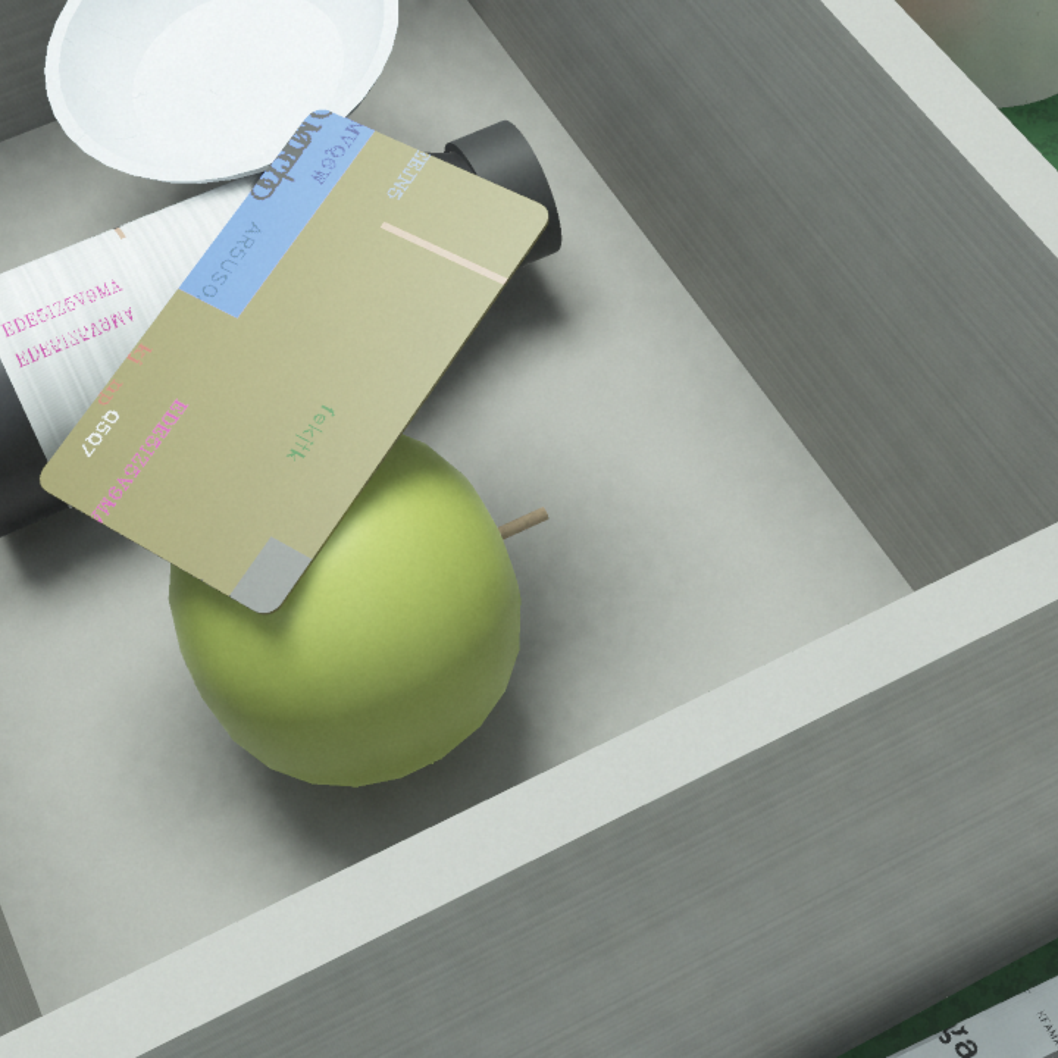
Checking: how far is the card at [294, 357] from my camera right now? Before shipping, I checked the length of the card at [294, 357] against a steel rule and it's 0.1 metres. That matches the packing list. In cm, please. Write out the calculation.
Real size = 10.0 cm (your figure)
Endpoints: (152, 552), (428, 155)
Apparent size = sqrt((428 - 152)^2 + (552 - 155)^2) = 484 px
Focal length ≈ 2060 px
Depth = focal length * real size / apparent size = 2060 * 10.0 / 484 = 42.6 cm
